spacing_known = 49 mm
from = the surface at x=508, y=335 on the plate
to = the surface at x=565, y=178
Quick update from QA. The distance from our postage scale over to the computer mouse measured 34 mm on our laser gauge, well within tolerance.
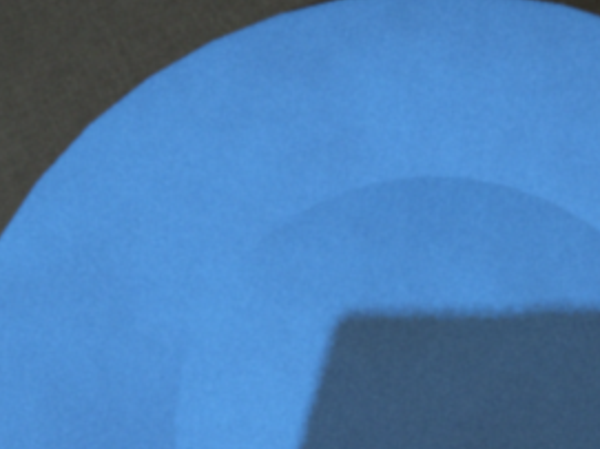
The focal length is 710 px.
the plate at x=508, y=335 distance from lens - 178 mm
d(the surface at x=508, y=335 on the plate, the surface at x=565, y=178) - 49 mm
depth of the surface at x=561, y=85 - 199 mm
